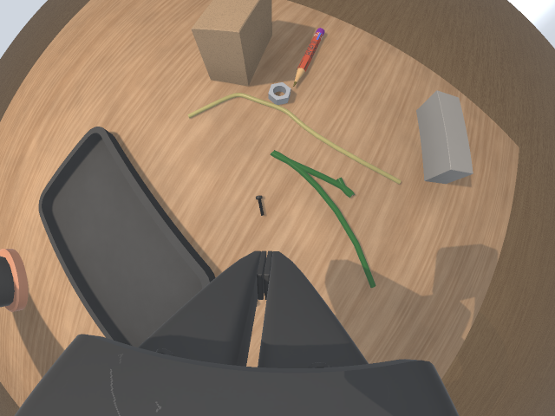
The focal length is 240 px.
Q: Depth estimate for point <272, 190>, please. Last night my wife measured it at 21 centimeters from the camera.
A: 21 centimeters.
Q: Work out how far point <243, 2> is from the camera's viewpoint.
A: About 15.4 centimeters.
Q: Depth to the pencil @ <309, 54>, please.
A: About 22 centimeters.
